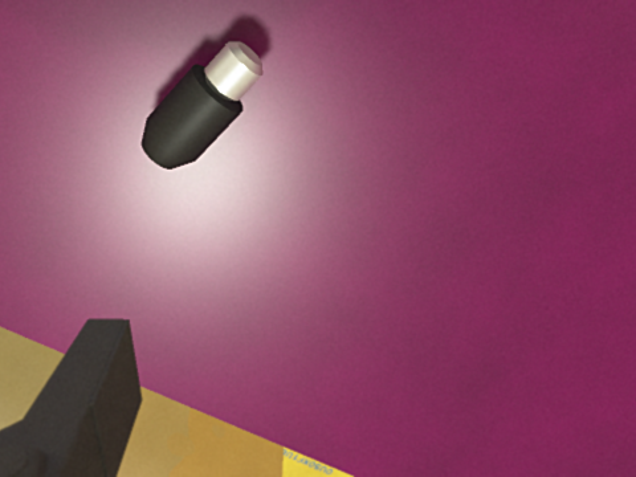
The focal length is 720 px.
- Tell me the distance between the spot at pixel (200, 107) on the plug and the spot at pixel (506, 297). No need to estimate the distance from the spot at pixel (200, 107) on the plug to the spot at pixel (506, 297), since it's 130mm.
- 130mm
